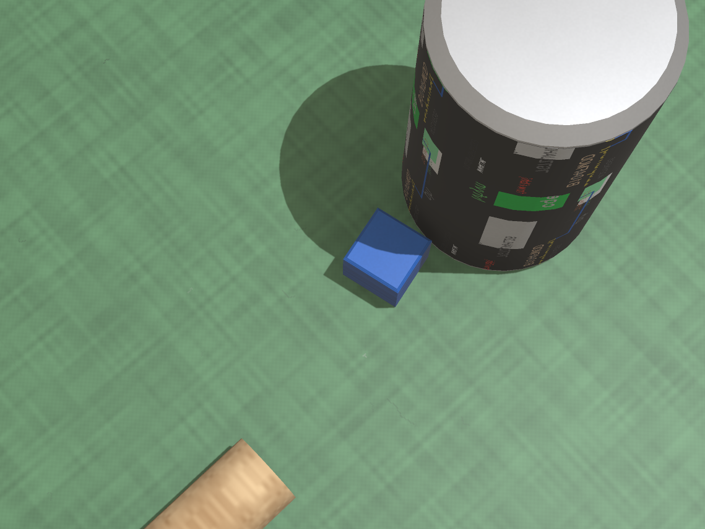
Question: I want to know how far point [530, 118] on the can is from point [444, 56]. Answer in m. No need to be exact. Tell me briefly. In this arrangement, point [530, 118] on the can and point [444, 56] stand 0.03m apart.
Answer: Straight line: 0.03m.

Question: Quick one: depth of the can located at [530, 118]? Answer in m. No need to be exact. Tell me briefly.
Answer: It's 0.33m away.

